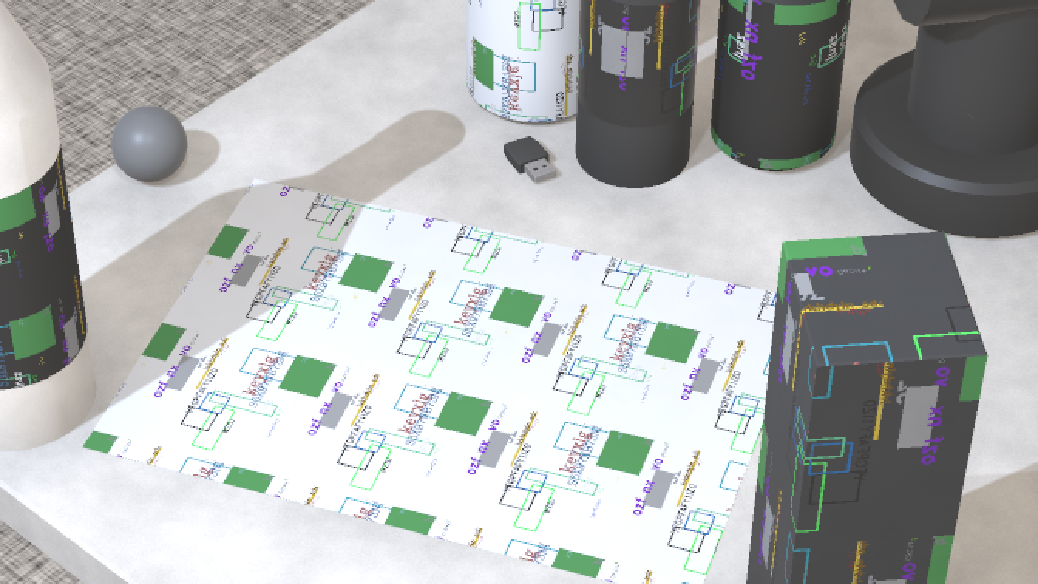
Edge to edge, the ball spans 0.04 metres.
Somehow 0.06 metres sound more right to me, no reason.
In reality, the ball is 0.04 metres wide.
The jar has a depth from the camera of 1.26 metres.
